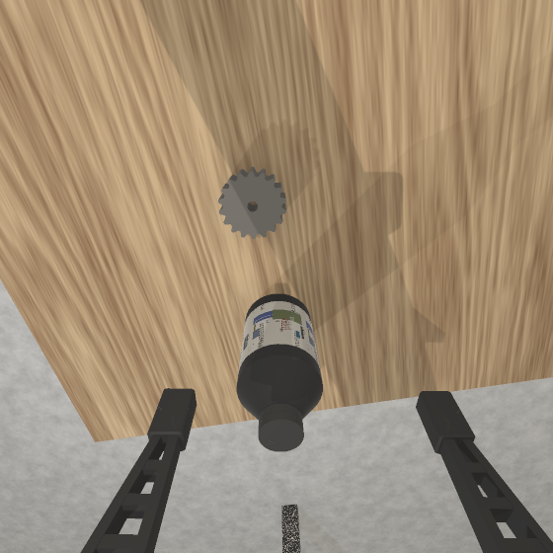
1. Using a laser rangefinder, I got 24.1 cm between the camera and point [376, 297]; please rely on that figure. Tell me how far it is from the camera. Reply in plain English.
It's 24.1 cm away.
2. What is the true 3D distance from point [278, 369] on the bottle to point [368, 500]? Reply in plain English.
I get 131.5 cm.
